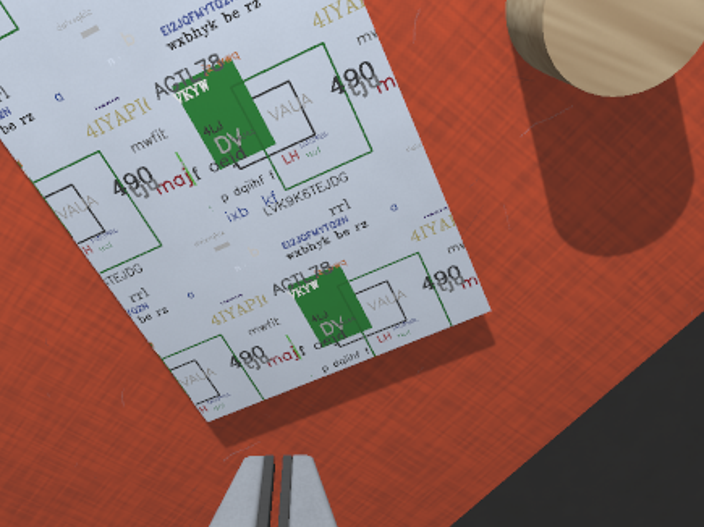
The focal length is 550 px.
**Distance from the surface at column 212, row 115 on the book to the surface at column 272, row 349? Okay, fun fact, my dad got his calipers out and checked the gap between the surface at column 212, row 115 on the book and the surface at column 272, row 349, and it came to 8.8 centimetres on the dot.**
8.8 centimetres

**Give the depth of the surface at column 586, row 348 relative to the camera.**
22.6 centimetres

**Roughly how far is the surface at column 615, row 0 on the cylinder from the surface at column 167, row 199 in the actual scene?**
13.9 centimetres

